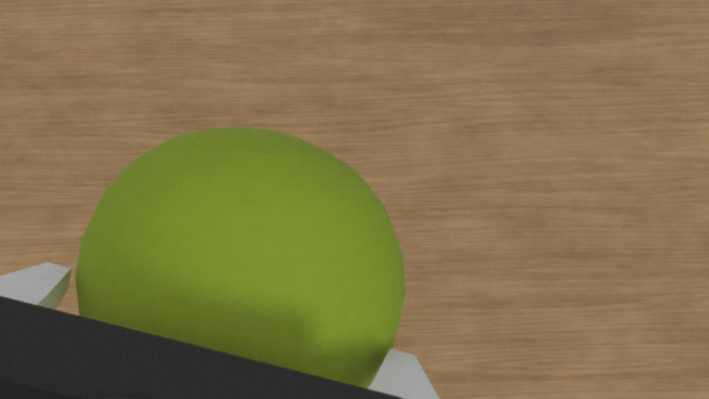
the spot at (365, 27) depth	299 cm.
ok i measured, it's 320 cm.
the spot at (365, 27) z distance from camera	320 cm.
